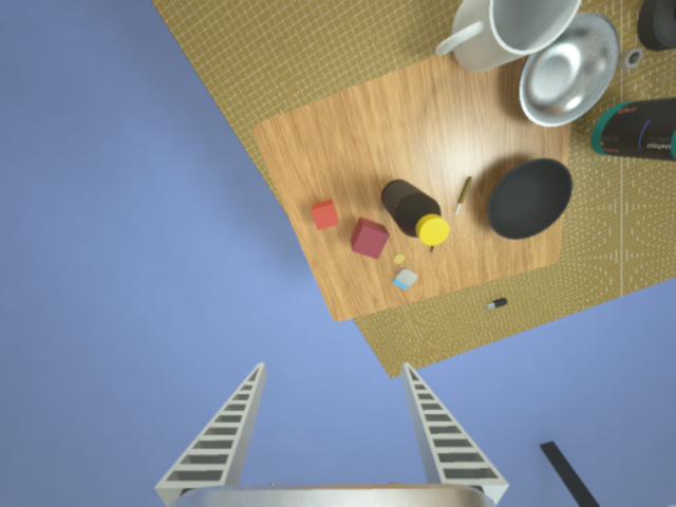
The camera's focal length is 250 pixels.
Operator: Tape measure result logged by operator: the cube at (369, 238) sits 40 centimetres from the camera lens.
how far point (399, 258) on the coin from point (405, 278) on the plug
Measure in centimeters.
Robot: 4.3 centimetres
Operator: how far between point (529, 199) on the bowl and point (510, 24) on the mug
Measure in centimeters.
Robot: 24.8 centimetres
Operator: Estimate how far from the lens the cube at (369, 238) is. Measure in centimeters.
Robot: 40 centimetres
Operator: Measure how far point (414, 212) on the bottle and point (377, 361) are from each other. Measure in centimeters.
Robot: 152.4 centimetres
